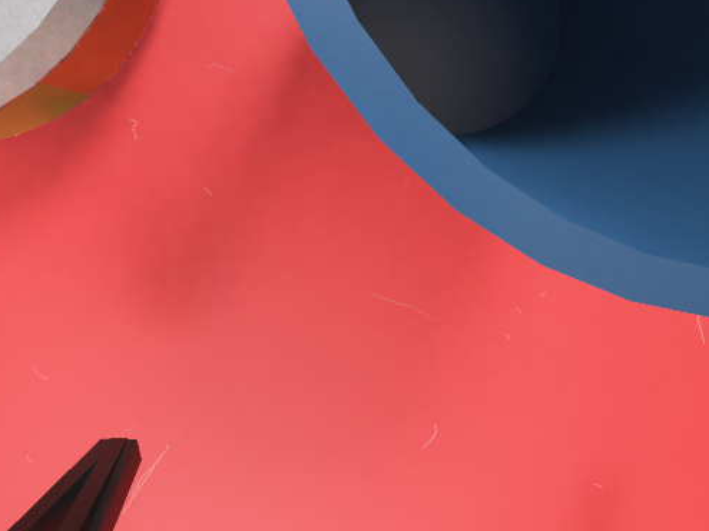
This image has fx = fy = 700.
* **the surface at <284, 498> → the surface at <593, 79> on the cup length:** 10.5 cm
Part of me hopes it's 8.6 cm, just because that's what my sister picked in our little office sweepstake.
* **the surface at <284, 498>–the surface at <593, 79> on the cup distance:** 10.5 cm
